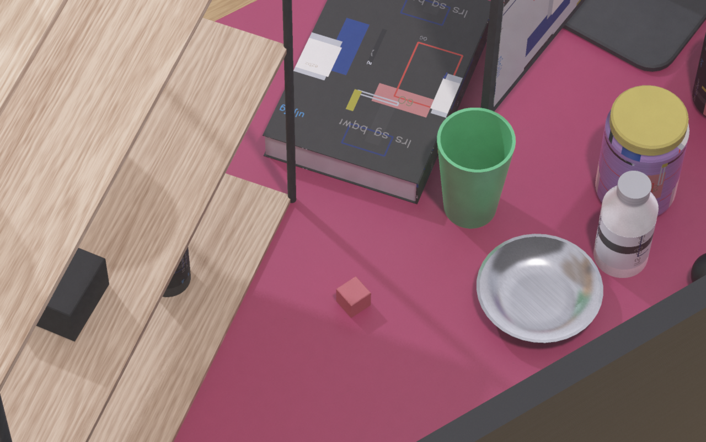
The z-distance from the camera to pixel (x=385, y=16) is 2.27 m.
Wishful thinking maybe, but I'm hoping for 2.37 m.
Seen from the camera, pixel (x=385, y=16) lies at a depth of 2.27 m.
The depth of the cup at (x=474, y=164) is 2.18 m.
